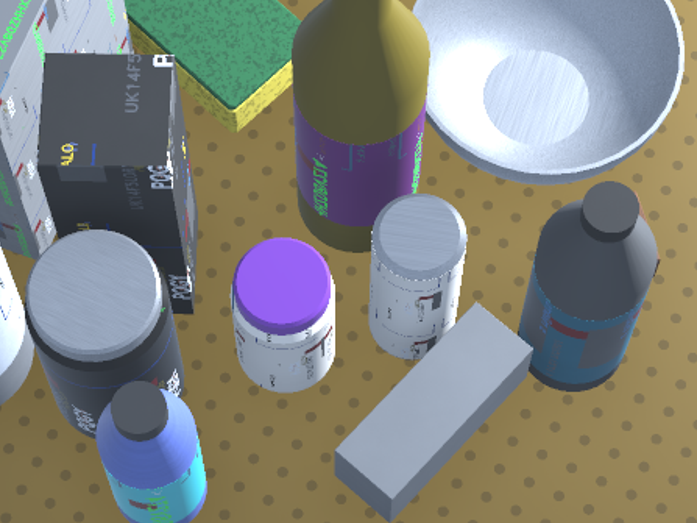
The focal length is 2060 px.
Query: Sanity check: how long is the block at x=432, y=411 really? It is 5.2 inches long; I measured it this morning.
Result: 5.2 inches.
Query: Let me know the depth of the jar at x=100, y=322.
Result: 44 inches from the camera.
